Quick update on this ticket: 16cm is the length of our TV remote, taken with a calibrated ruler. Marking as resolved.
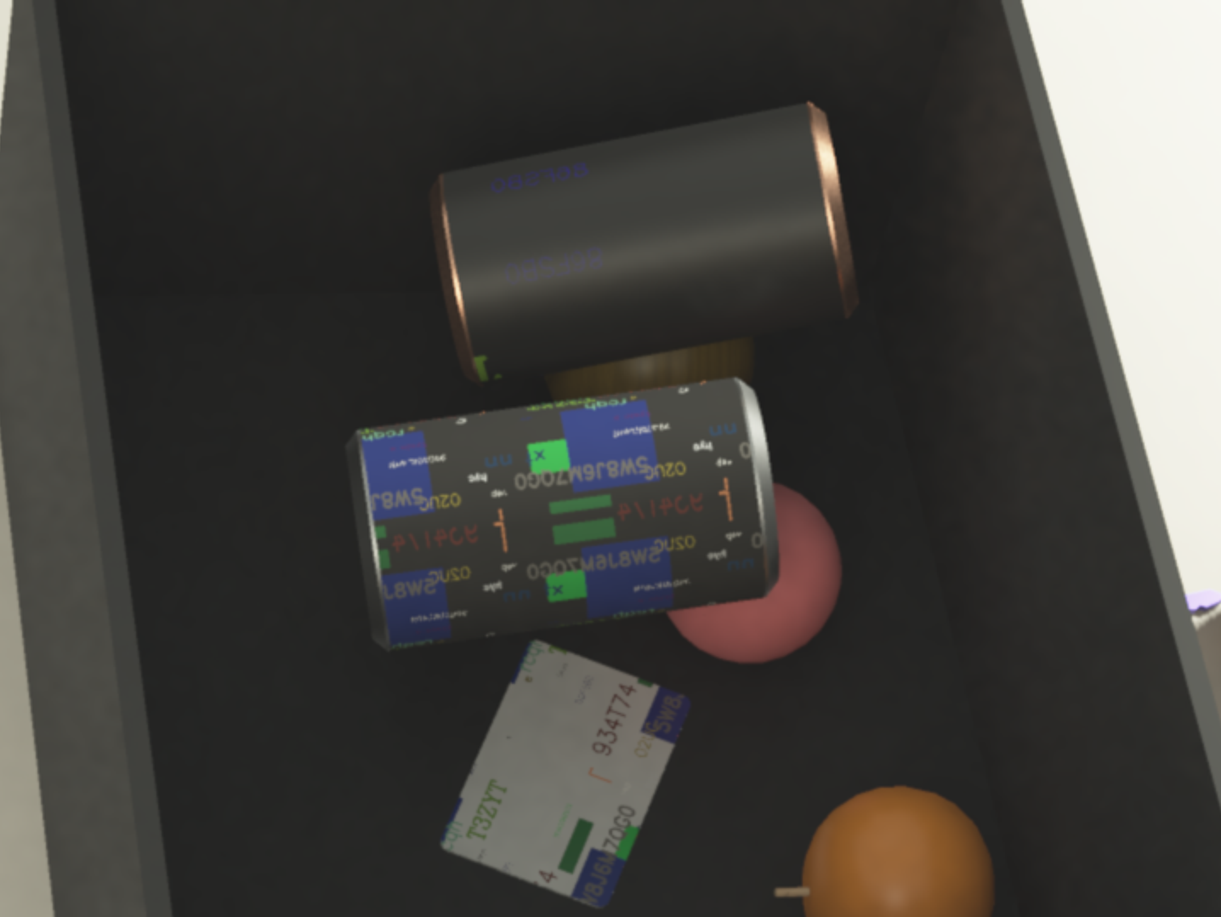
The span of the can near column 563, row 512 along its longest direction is 12cm.
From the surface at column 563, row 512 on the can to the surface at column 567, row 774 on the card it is 10cm.
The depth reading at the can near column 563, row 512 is 145cm.
